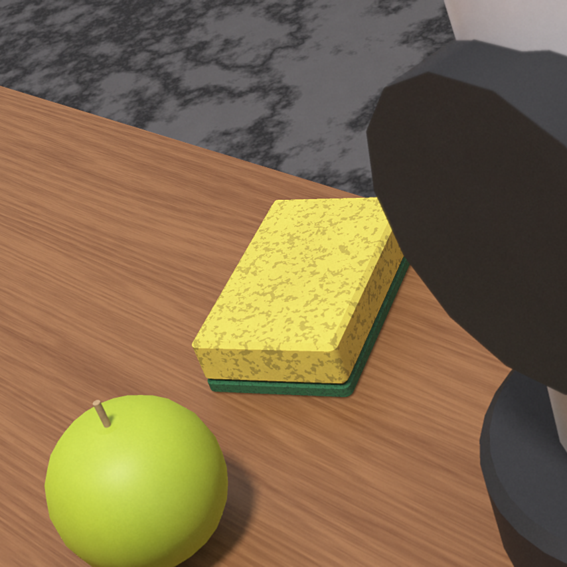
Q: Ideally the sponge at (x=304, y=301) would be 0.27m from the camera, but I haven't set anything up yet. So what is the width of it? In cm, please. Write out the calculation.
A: Distance ≈ 54.2 cm
Edges: (235, 268), (379, 331)
Apparent size = √((379 − 235)² + (331 − 268)²) = 157 px
Focal length ≈ 1390 px
Real size = distance × apparent size / focal length = 54.2 × 157 / 1390 = 6.1 cm
